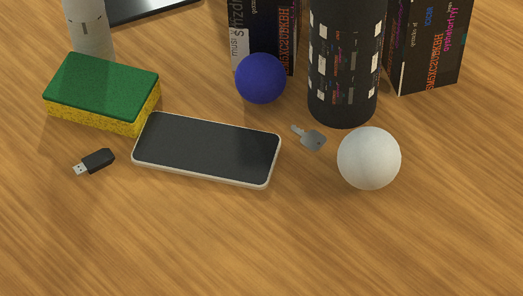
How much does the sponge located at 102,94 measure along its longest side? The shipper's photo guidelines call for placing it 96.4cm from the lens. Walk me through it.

Depth ~ 105.2 cm
Opposite edges: (51, 79), (153, 107)
Apparent span = sqrt((153 - 51)**2 + (107 - 79)**2) = 106 px
Focal length ~ 960 px
Physical span = depth * apparent span / focal length = 105.2 * 106 / 960 = 11.6 cm
